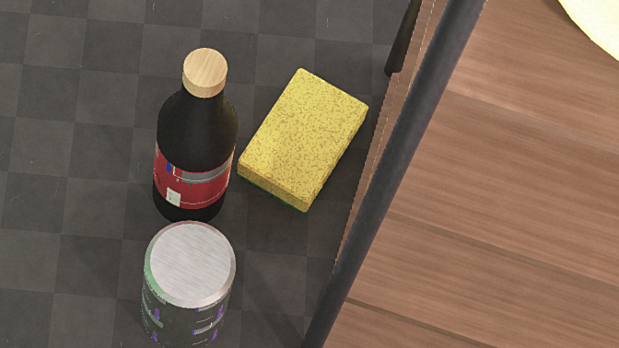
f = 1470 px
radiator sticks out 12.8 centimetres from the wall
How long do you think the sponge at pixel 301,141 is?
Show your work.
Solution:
Depth ≈ 120.7 cm
Edges: (267, 193), (335, 86)
Span in pixels = √((335 − 267)² + (193 − 86)²) = 127 px
Real span = depth × span in pixels / focal length = 120.7 × 127 / 1470 = 10.4 cm
